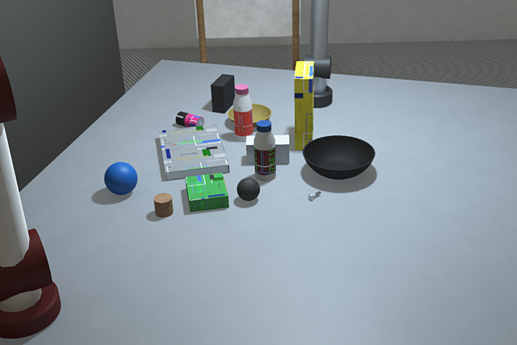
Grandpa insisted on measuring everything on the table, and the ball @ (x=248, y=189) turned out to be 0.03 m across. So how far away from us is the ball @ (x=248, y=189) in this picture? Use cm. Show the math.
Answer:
Physical size ≈ 3.0 cm, as given
Edges: (237, 189), (259, 189)
Apparent size = 259 - 237 = 22 px
Focal length ≈ 720 px
Depth = focal length * physical size / apparent size = 720 * 3.0 / 22 = 98.2 cm
